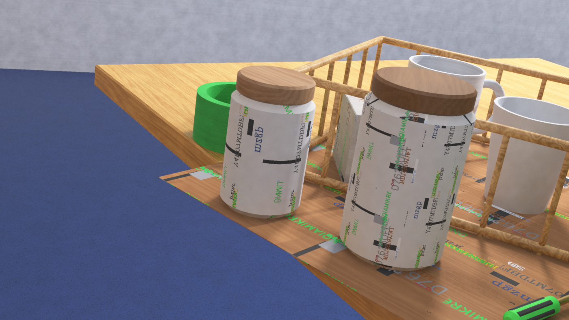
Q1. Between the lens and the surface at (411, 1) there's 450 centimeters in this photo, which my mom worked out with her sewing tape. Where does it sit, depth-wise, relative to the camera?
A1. 450 centimeters

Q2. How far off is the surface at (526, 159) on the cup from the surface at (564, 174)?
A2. 8 centimeters

